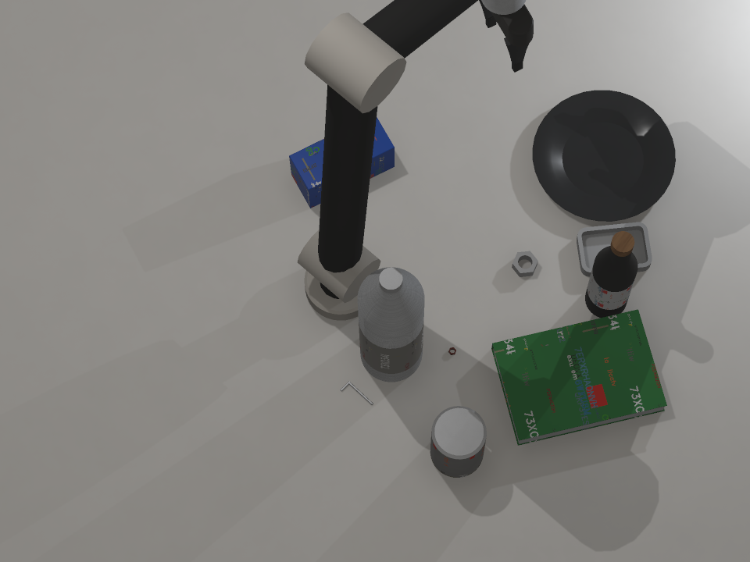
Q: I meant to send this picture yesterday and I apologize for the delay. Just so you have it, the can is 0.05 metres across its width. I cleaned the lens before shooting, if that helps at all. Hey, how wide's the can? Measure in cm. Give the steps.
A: Actual size = 5.0 cm (as stated)
There's nothing to calculate: the width is 5.0 cm.
